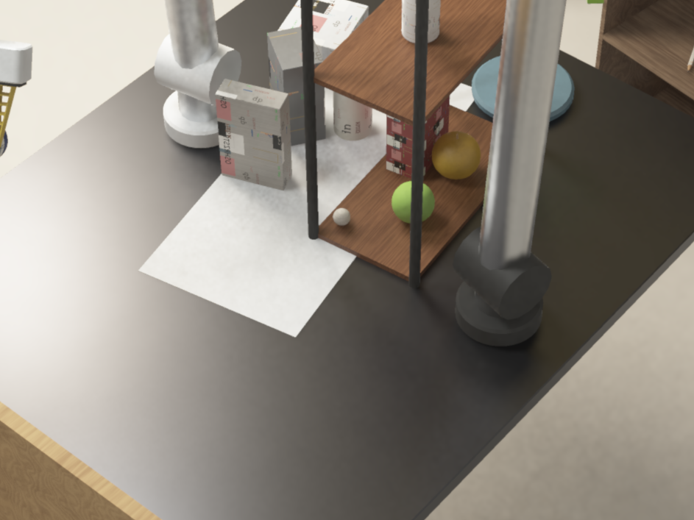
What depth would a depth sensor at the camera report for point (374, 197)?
278 centimetres
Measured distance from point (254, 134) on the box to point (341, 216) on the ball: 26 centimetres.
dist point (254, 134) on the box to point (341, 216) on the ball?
26 centimetres
